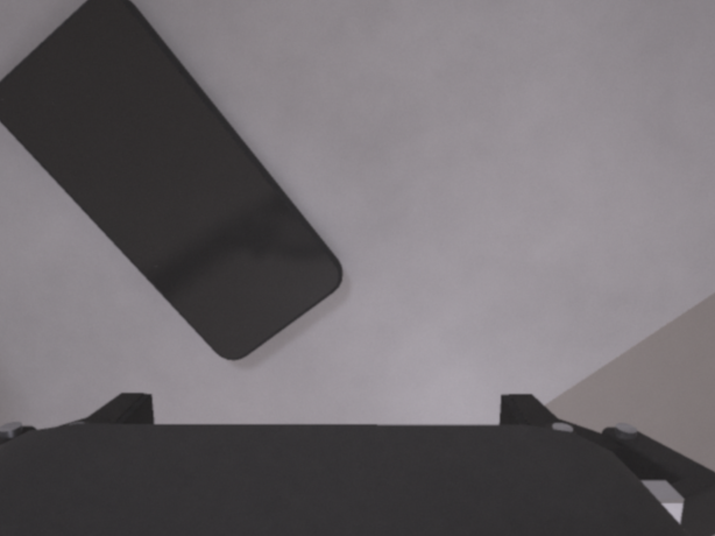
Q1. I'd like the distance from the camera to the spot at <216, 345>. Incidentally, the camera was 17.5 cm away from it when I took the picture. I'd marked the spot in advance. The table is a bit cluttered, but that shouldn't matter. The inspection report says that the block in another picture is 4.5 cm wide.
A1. 17.5 cm

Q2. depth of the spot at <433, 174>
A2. 16.5 cm

